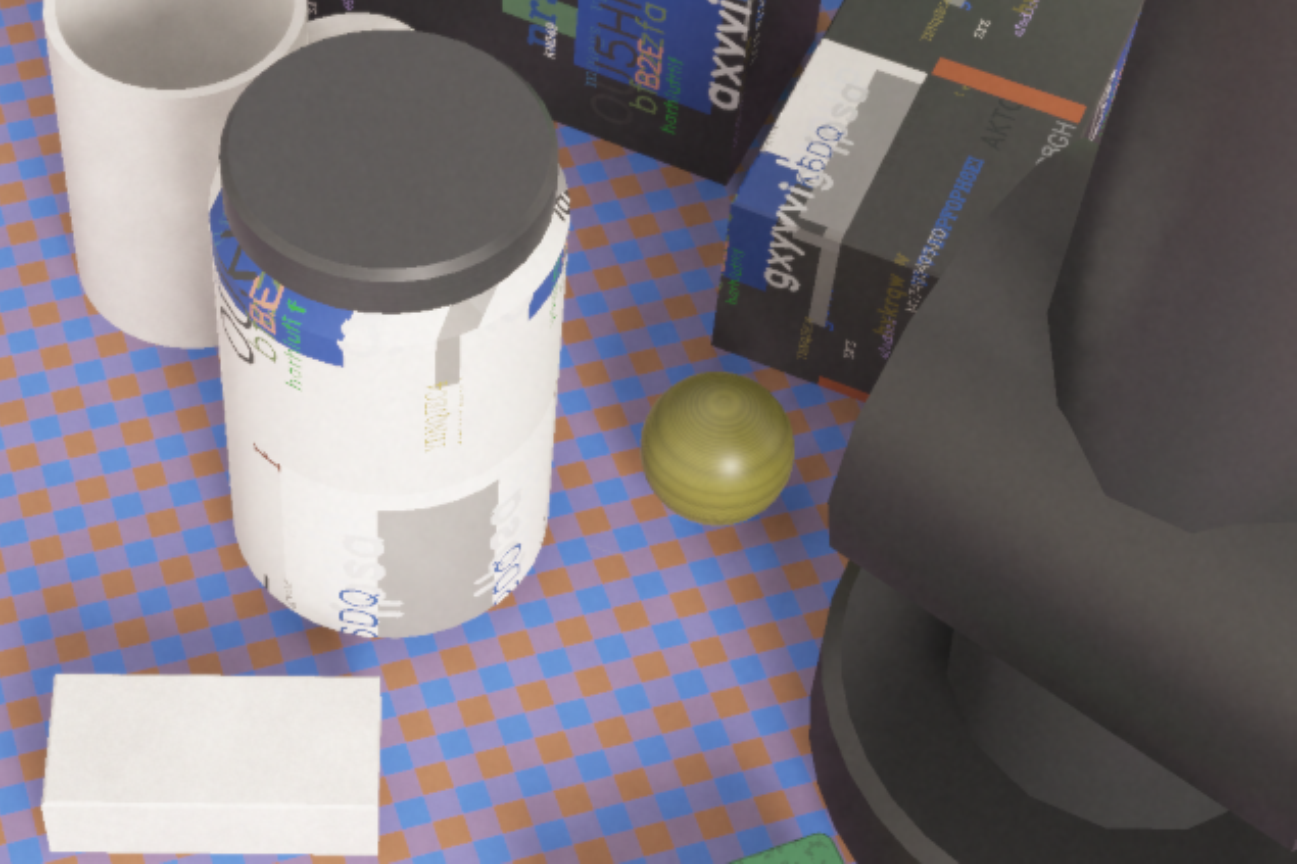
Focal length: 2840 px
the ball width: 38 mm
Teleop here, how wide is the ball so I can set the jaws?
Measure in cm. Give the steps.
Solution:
Physical size = 3.8 cm, as given
No estimate is needed, so the answer is 3.8 cm.
